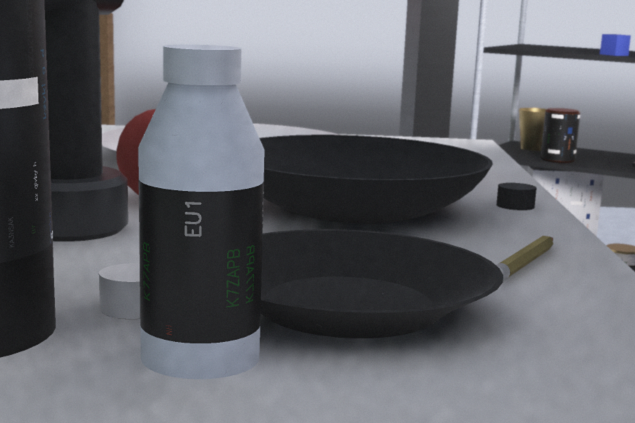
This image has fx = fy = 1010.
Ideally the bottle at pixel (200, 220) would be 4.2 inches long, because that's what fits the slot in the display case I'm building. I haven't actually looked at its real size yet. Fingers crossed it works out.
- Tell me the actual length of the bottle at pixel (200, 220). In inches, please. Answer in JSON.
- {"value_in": 5.1}
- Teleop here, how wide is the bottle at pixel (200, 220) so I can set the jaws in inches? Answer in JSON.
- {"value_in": 1.9}
